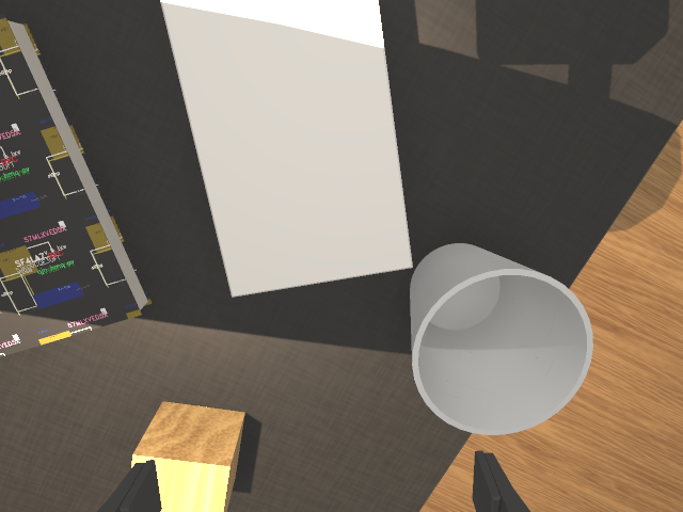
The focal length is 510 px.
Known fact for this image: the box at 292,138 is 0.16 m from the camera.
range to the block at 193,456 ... 0.227 m
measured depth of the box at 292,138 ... 0.16 m
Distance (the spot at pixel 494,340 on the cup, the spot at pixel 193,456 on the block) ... 0.143 m
